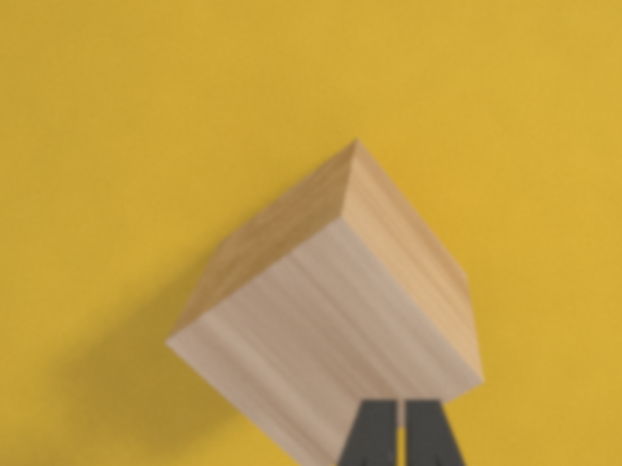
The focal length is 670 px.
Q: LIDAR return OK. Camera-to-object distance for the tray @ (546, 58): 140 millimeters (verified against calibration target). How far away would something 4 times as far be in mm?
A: 560 millimeters
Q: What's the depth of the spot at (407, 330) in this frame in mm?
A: 121 millimeters
